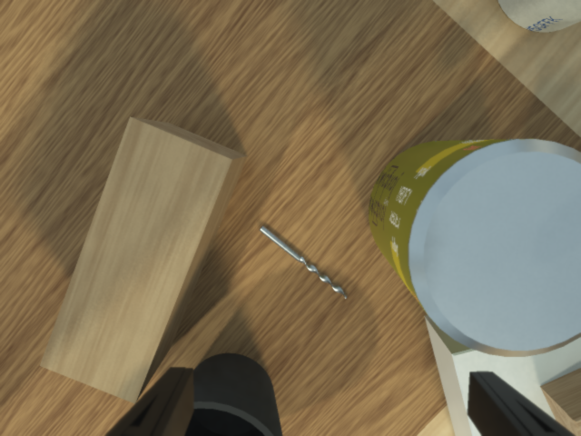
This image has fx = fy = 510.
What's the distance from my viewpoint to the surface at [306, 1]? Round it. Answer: 0.26 metres
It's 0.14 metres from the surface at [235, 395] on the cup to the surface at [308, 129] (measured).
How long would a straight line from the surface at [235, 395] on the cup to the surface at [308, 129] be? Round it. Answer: 0.14 metres
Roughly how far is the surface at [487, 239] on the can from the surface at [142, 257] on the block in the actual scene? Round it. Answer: 0.14 metres
